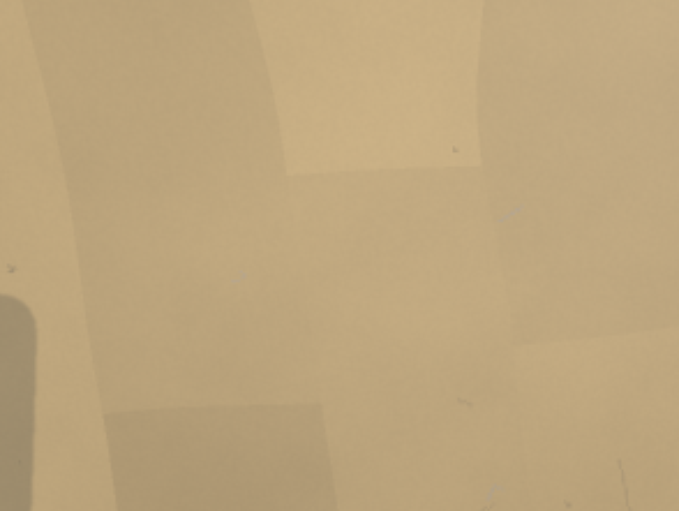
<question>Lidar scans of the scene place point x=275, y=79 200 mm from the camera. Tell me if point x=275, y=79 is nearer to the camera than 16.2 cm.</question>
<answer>No.</answer>
